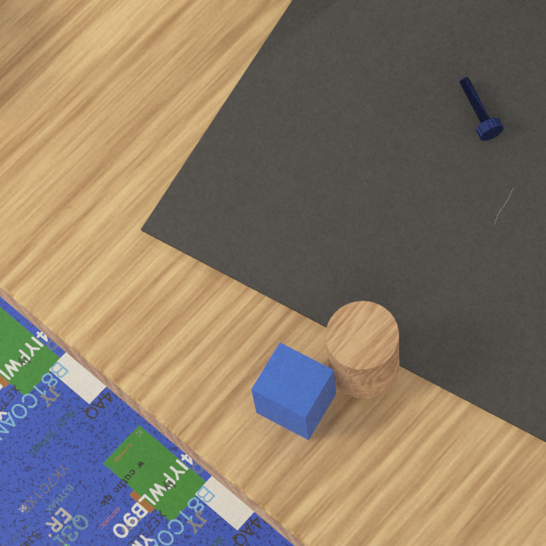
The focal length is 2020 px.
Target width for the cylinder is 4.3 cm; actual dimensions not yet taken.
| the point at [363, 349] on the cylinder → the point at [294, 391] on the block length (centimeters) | 4.1 |
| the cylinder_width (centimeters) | 3.6 |
